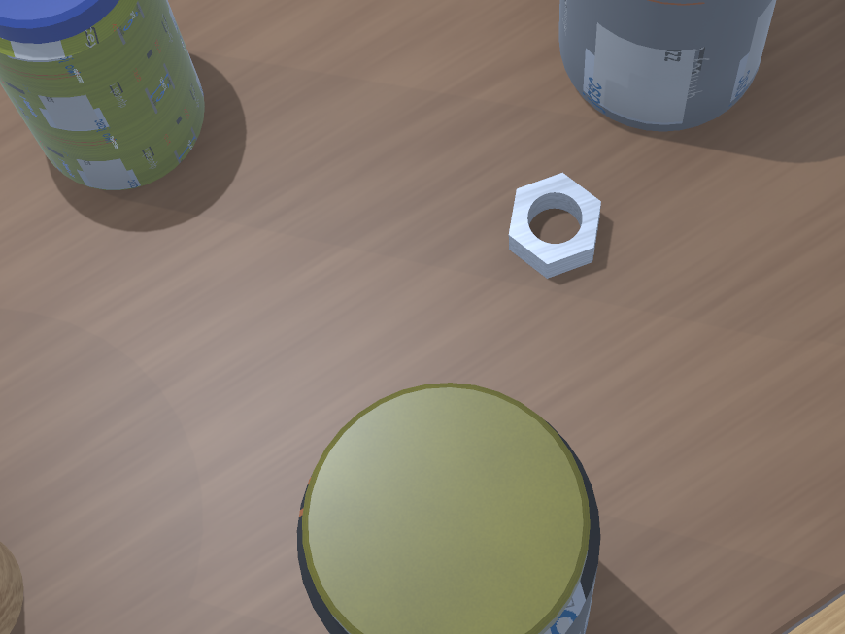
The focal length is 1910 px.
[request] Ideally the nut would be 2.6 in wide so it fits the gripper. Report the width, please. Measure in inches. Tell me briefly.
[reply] Width-wise, the nut comes in at 1.3 in.
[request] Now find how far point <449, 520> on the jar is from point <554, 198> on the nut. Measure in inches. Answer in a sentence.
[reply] A straight line from point <554, 198> on the nut to point <449, 520> on the jar would be 8.2 in long.
